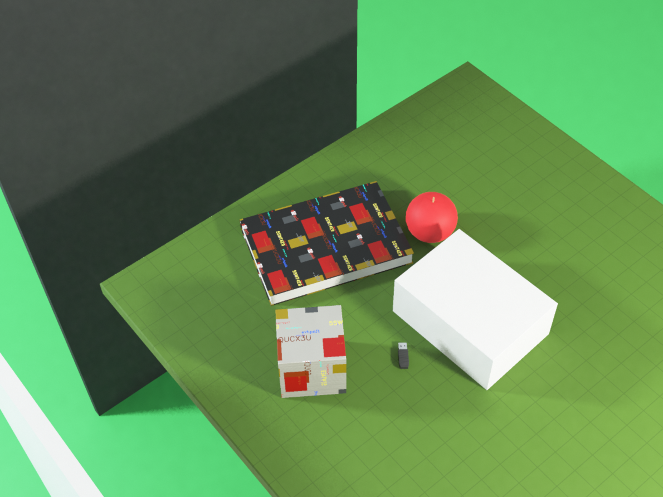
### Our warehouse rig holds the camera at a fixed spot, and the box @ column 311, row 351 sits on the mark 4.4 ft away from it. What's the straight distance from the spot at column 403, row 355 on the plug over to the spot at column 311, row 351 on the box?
0.5 ft

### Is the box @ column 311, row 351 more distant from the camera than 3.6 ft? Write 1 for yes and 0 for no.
1

